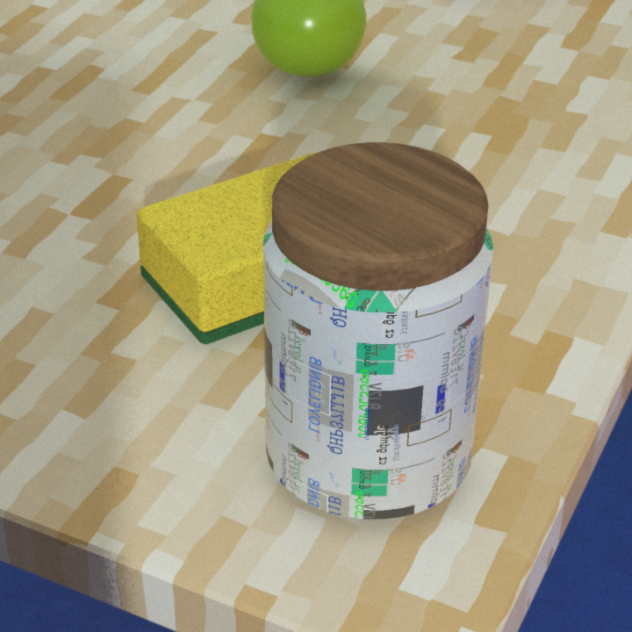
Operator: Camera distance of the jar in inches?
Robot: 19
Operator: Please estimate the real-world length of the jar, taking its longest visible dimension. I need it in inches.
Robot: 5.4
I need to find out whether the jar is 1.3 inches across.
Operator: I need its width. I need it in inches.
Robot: 3
